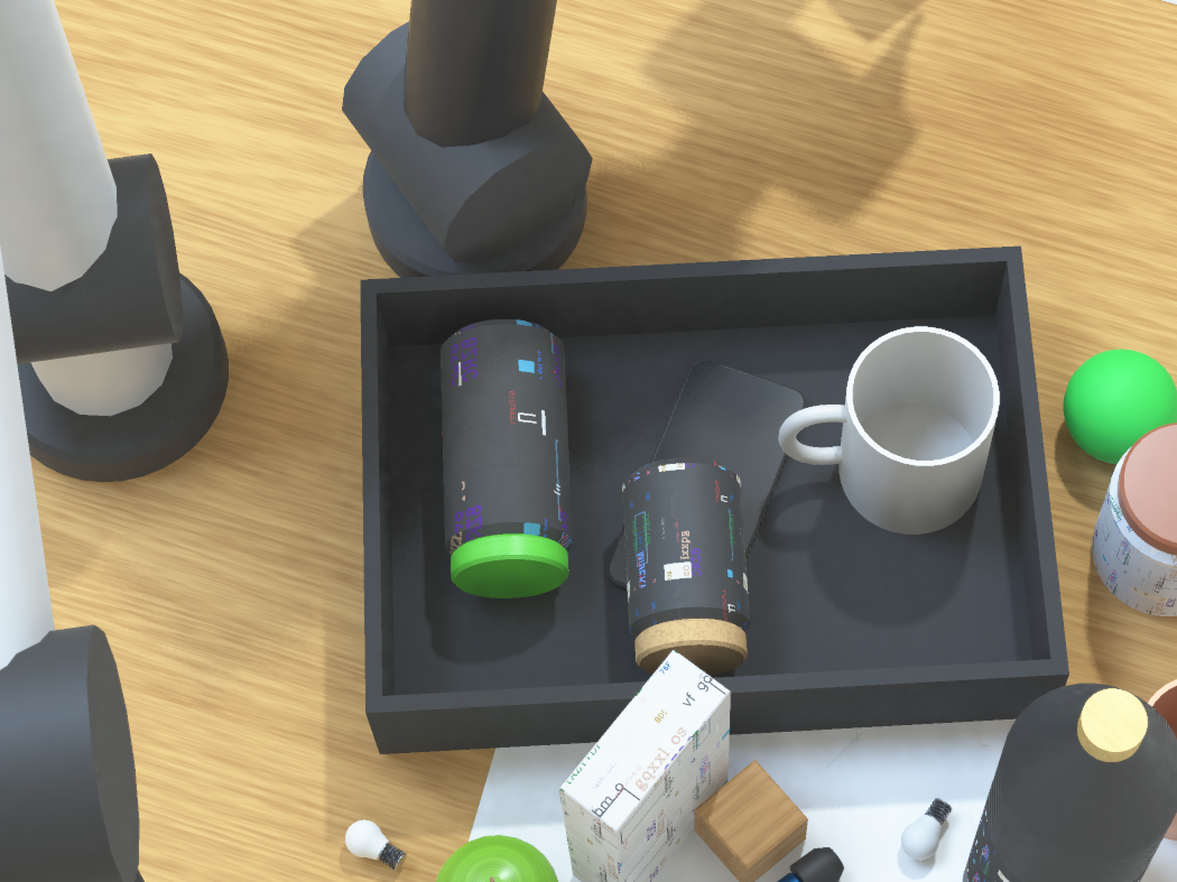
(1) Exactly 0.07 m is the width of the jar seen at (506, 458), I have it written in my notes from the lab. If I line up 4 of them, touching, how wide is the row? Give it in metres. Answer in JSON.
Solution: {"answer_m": 0.28}
